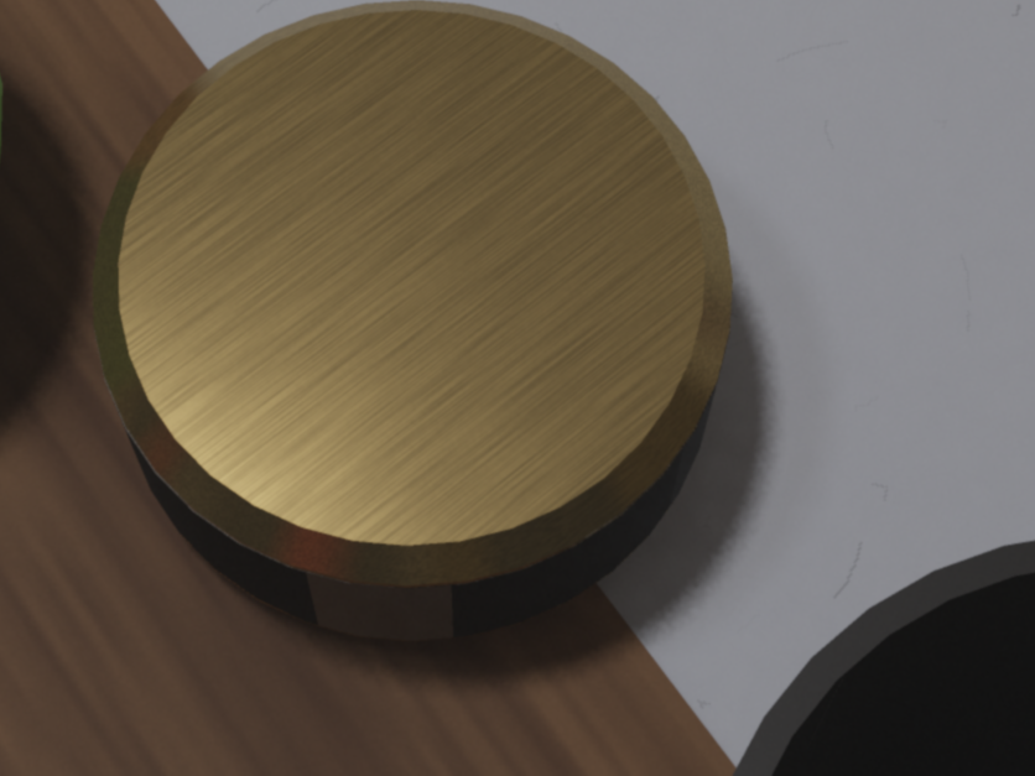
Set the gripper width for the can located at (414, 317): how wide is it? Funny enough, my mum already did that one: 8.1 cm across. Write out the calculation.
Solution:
Physical size = 8.1 cm (from the question)
No estimate is needed, so the answer is 8.1 cm.
